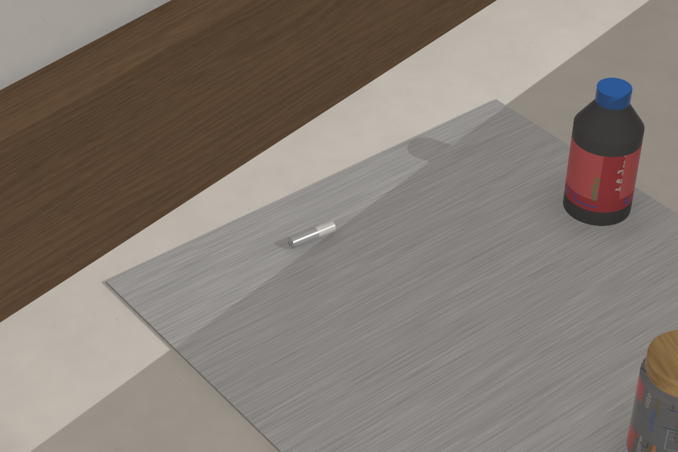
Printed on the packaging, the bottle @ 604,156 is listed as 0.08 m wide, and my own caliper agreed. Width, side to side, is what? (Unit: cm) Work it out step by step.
Physical size = 8.0 cm (given)
There's nothing to calculate: the width is 8.0 cm.
